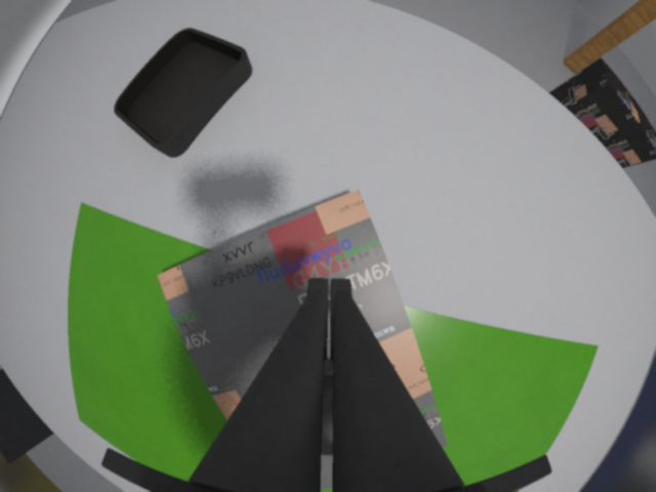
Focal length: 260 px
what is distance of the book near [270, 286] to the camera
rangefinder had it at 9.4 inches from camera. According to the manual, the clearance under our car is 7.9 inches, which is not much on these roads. The camera is 9.4 inches from the book near [270, 286].
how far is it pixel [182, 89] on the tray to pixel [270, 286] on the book I get 10.9 inches.
